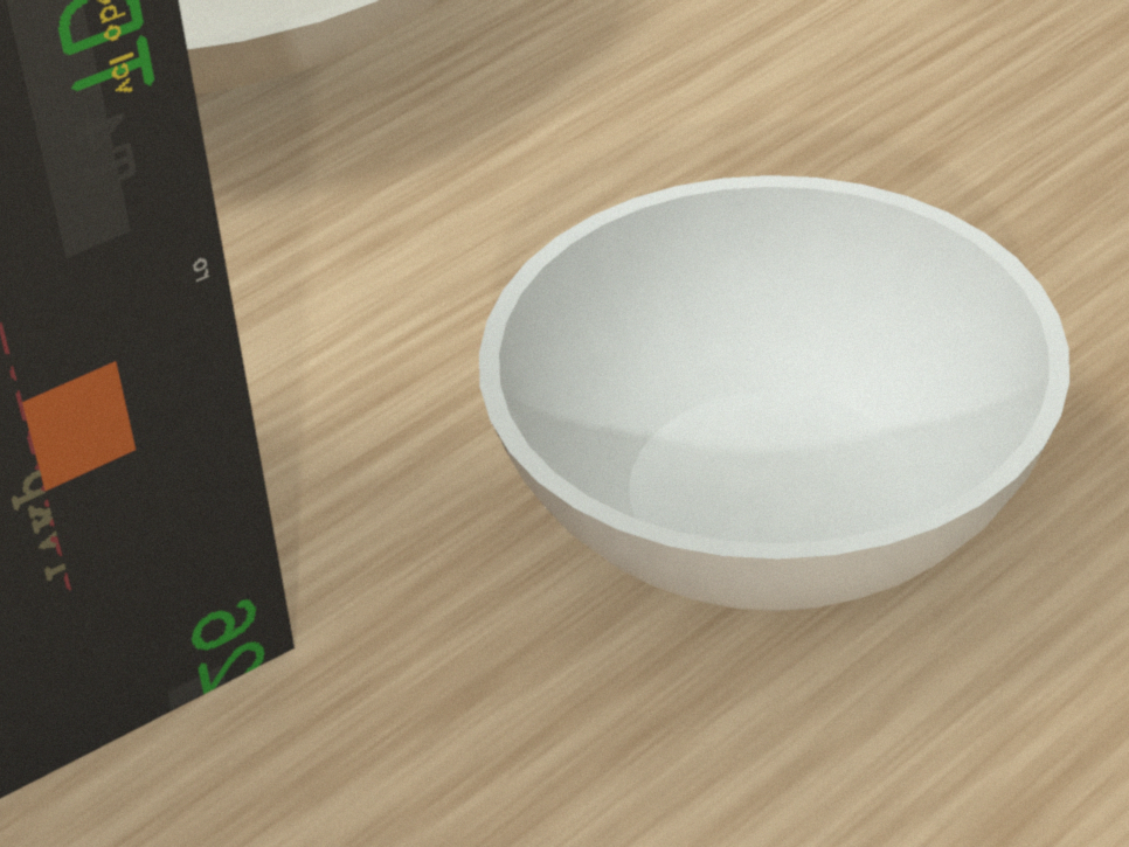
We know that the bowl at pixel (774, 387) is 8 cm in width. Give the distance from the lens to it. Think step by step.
Real size ≈ 8.0 cm (given)
Endpoints: (482, 393), (1066, 393)
Size in pixels = 1066 - 482 = 584 px
Focal length ≈ 2540 px
Distance from the camera = focal length * real size / size in pixels = 2540 * 8.0 / 584 = 34.8 cm
